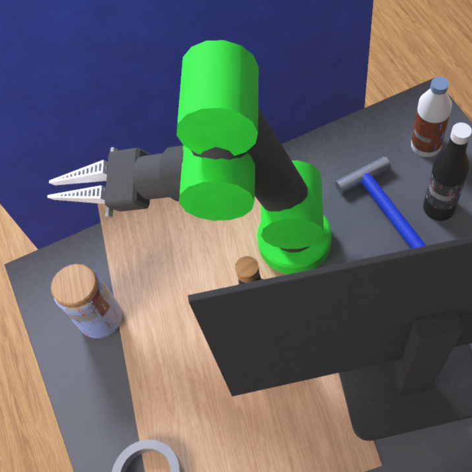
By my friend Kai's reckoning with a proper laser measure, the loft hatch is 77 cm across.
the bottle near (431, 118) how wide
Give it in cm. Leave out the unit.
6

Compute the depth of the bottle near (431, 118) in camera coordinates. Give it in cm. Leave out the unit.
118

